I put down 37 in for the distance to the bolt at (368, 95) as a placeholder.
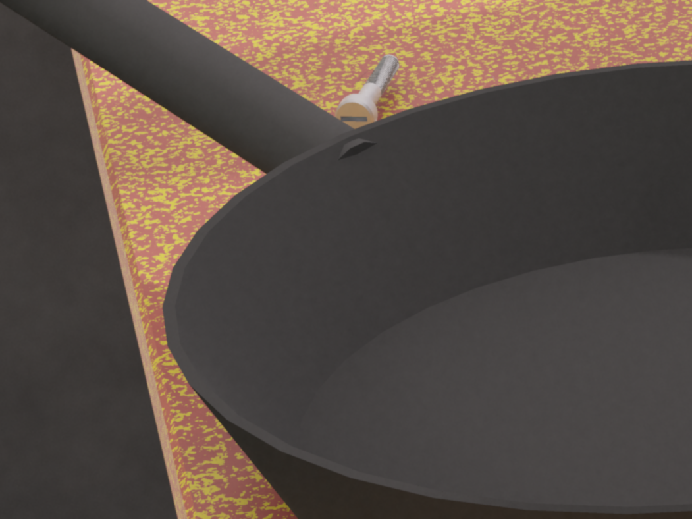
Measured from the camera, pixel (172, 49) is 40.3 in away.
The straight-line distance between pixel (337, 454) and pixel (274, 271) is 2.3 in.
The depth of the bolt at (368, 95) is 43.4 in.
